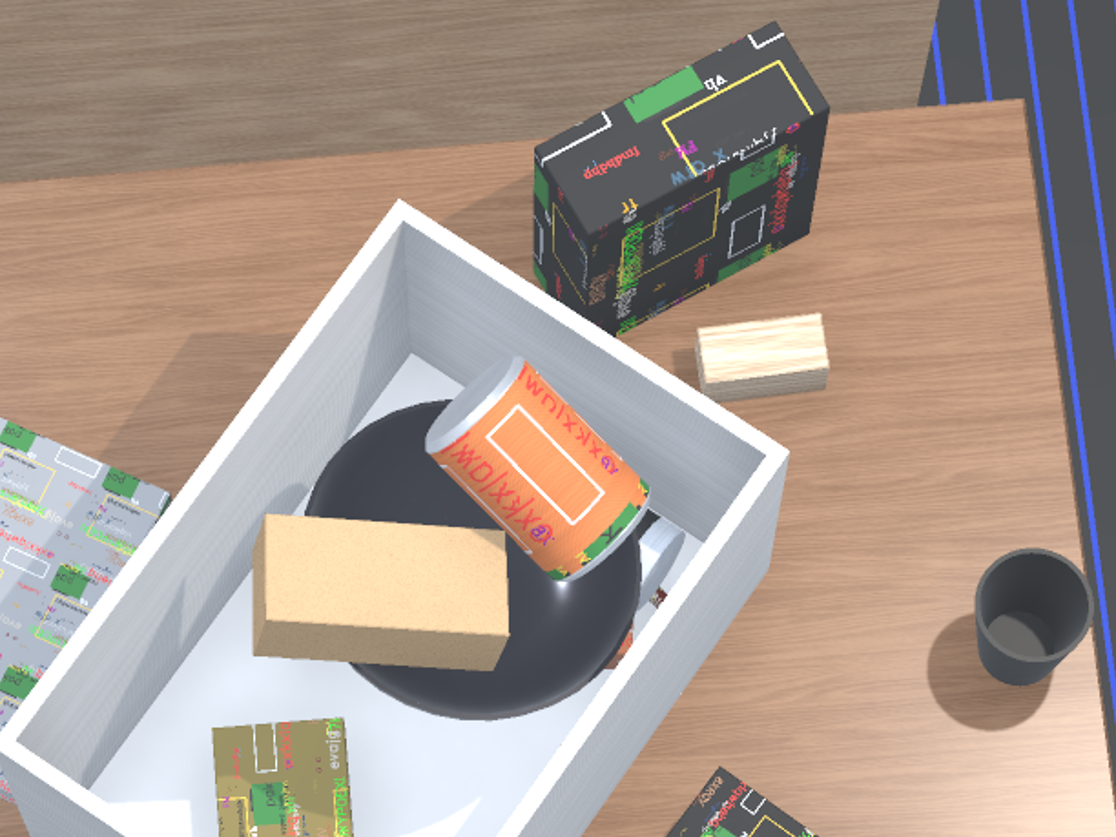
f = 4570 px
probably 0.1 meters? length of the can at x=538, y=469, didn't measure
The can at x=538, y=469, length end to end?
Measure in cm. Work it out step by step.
Distance from the camera ≈ 249.4 cm
Edge pixels: (461, 392), (616, 546)
Size in the image = √((616 - 461)² + (546 - 392)²) = 218 px
Physical size = distance from the camera × size in the image / focal length = 249.4 × 218 / 4570 = 11.9 cm
